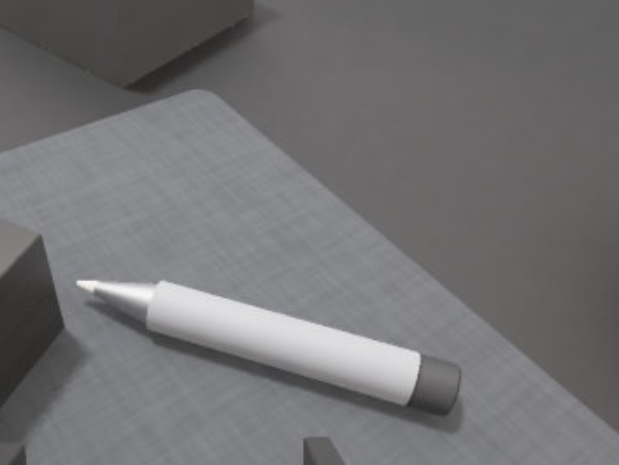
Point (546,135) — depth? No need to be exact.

Roughly 33 cm from the viewpoint.

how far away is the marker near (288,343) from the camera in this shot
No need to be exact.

It's about 19 cm away.

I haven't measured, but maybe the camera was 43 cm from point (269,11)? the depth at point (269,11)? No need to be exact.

It's about 40 cm away.

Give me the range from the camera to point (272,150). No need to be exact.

It's roughly 29 cm from the lens.

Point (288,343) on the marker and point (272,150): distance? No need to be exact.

Somewhere around 13 cm.

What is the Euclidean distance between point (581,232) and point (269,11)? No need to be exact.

Looks like 23 cm.

